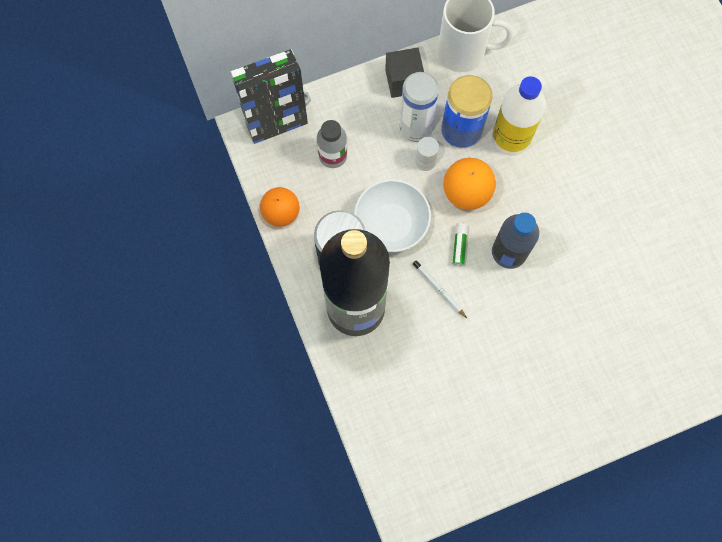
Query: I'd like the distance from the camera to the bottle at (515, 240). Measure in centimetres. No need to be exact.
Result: 121 centimeters.
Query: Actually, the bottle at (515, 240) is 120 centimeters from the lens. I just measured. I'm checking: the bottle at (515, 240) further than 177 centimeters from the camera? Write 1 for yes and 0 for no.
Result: 0
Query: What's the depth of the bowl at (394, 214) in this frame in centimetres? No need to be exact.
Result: It's 132 centimeters away.
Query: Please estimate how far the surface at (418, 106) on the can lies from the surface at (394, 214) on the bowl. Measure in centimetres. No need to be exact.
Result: 17 centimeters
